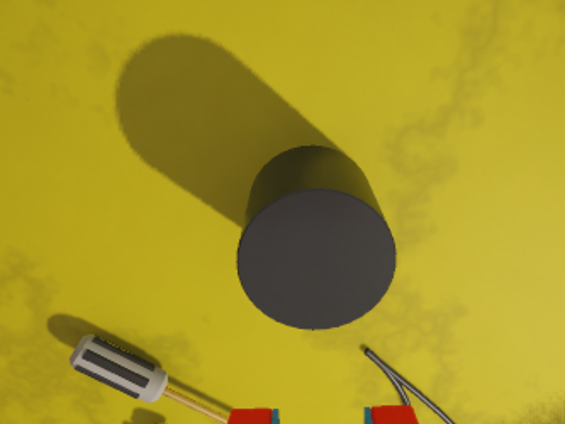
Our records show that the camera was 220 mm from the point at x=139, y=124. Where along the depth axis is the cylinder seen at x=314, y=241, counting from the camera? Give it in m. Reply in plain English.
Depth: 0.173 meters.
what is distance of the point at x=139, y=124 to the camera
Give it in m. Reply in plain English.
From what you told me, 0.22 meters.
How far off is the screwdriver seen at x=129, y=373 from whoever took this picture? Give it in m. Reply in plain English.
0.25 meters.
